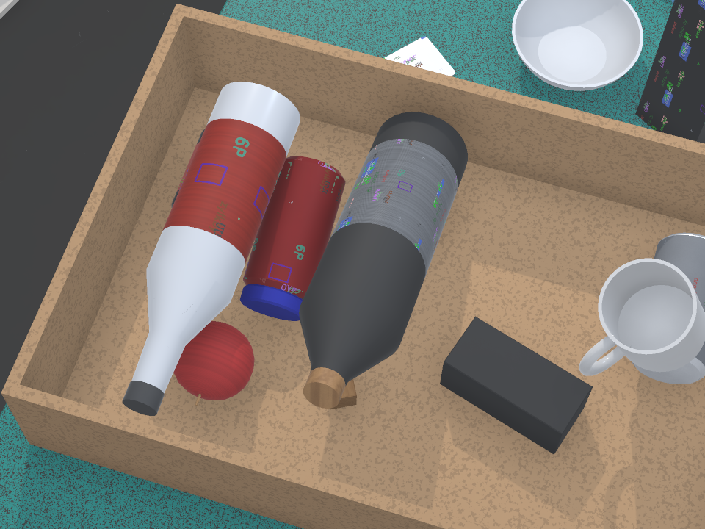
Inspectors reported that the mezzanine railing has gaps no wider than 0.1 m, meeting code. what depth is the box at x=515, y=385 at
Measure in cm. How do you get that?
Actual size ≈ 6.8 cm
Edges: (494, 416), (533, 352)
Size in the image = √((533 − 494)² + (416 − 352)²) = 75 px
Focal length ≈ 1460 px
Depth = focal length × actual size ÷ size in the image = 1460 × 6.8 ÷ 75 = 132.4 cm
